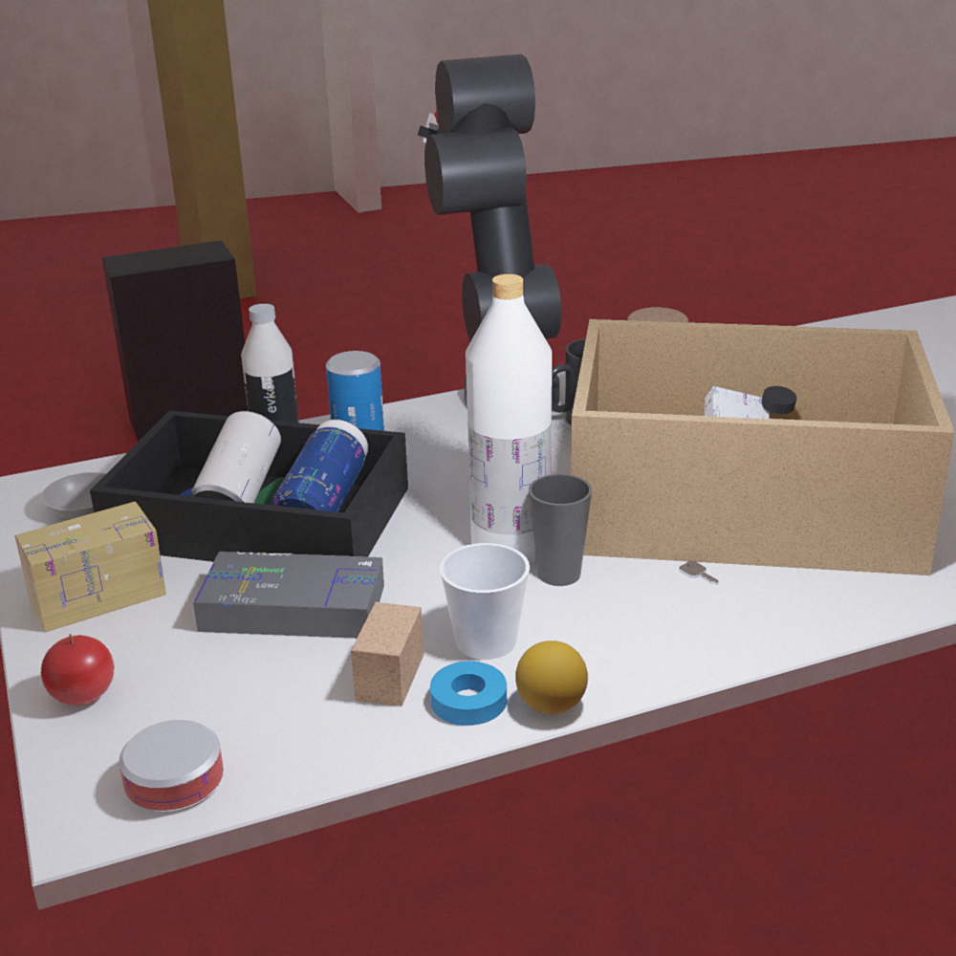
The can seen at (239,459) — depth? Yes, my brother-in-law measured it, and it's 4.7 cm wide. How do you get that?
Actual size = 4.7 cm (as stated)
Opposite edges: (212, 448), (266, 474)
Apparent size = √((266 − 212)² + (474 − 448)²) = 60 px
Focal length ≈ 1310 px
Depth = focal length × actual size ÷ apparent size = 1310 × 4.7 ÷ 60 = 102.6 cm
